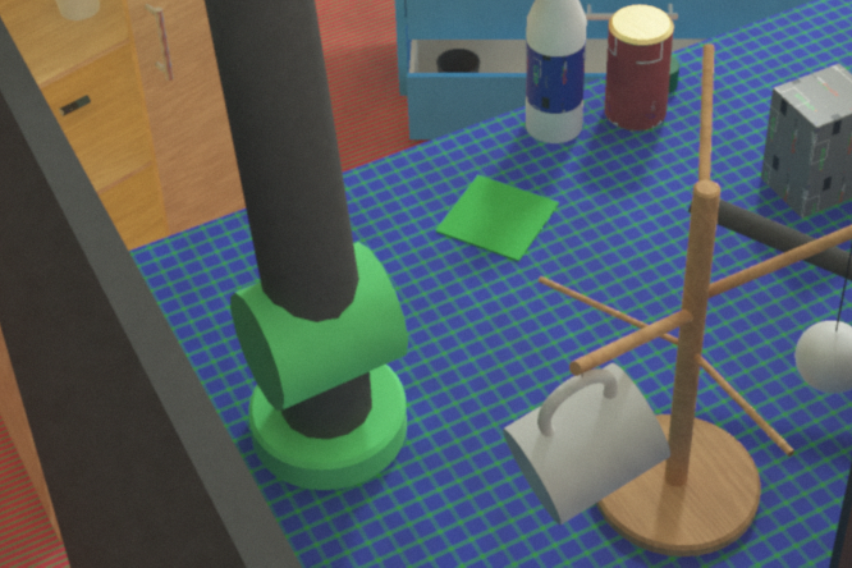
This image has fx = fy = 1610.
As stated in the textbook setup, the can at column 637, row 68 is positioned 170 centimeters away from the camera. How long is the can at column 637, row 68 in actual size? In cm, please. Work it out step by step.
Depth = 170.0 cm (as stated)
Edges: (635, 131), (641, 6)
Size in pixels = √((641 − 635)² + (131 − 6)²) = 125 px
Actual size = depth × size in pixels ÷ focal length = 170.0 × 125 ÷ 1610 = 13.2 cm
